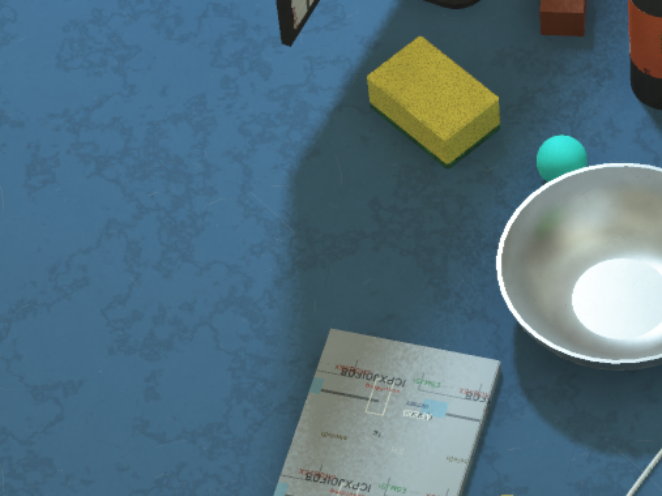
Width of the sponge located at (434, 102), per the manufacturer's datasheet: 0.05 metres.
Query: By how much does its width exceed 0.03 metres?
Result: 0.02 metres
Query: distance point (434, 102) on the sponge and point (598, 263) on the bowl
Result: 0.14 metres
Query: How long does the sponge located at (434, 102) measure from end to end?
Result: 0.07 metres
